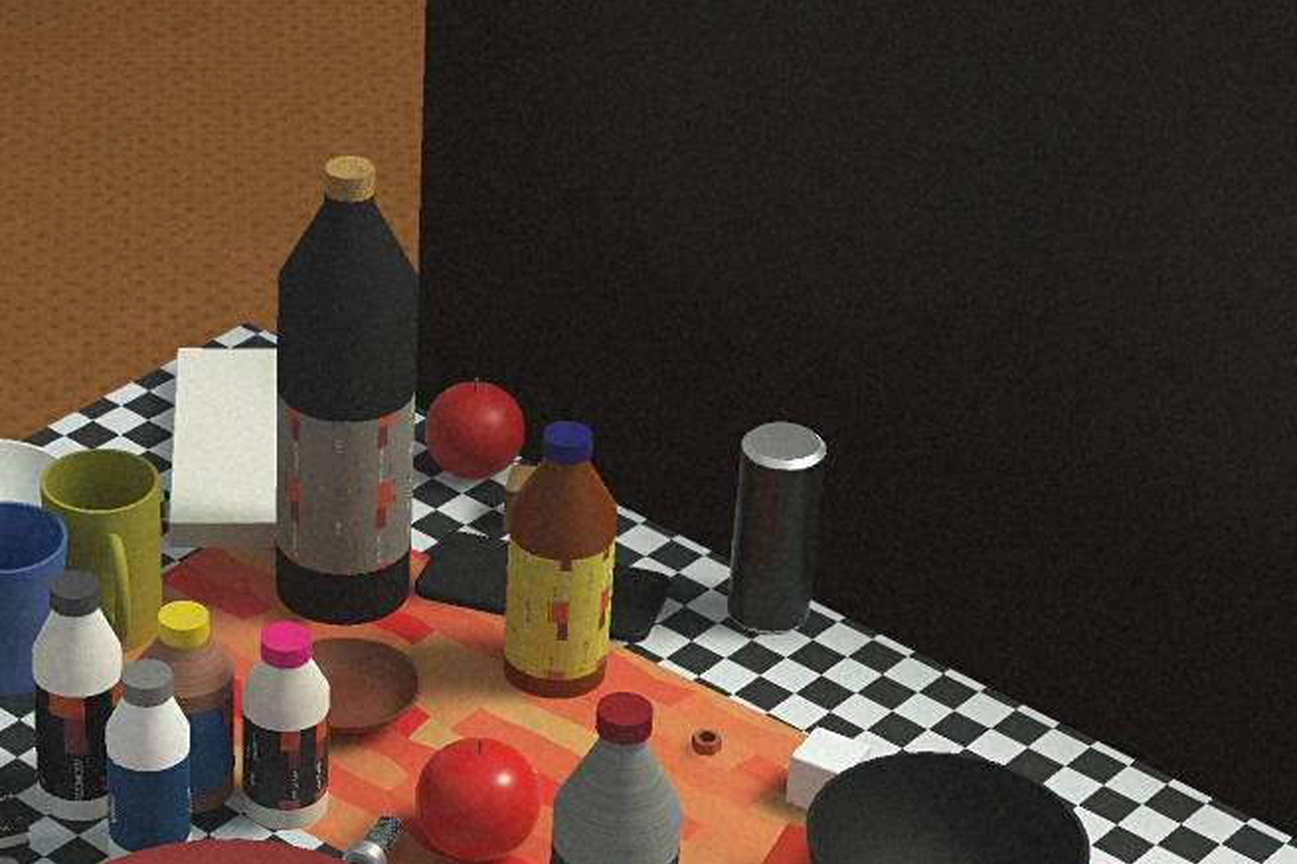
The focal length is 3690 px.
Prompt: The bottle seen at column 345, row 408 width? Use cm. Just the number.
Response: 9

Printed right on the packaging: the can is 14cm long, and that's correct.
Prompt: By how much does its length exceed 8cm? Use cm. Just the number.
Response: 6

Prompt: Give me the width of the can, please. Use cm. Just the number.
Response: 5

